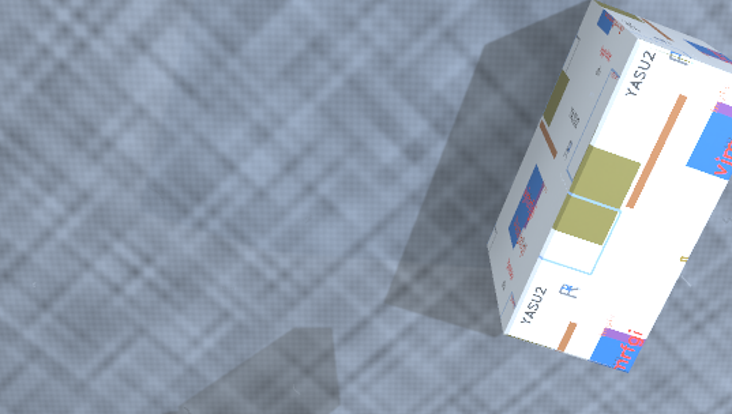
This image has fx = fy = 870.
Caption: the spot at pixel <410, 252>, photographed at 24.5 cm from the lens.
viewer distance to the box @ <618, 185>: 18.1 cm
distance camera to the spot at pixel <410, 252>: 24.5 cm
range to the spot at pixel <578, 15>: 21.7 cm
